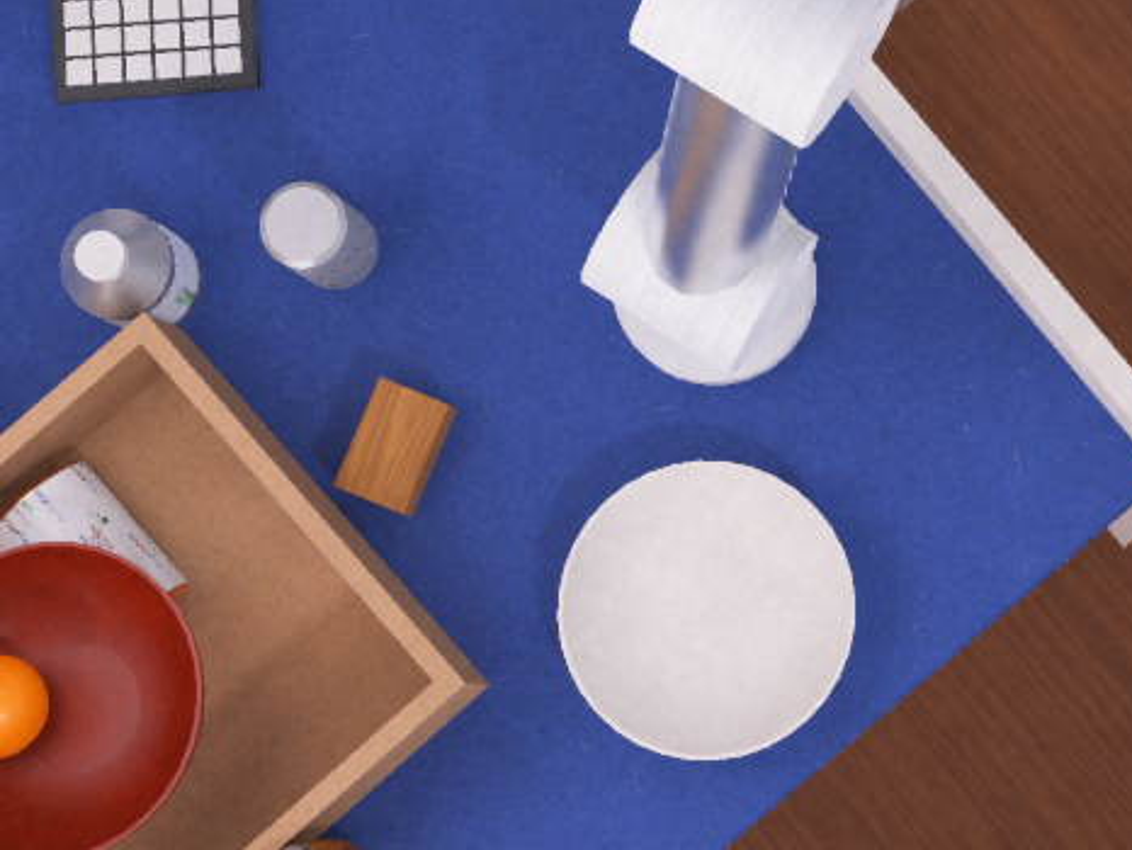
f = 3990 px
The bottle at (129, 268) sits 2.42 meters from the camera.
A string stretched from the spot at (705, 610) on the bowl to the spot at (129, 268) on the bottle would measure 0.42 meters.
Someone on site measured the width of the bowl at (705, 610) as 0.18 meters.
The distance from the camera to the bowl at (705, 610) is 2.47 meters.
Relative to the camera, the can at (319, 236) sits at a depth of 2.38 meters.
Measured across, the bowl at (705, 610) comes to 0.18 meters.
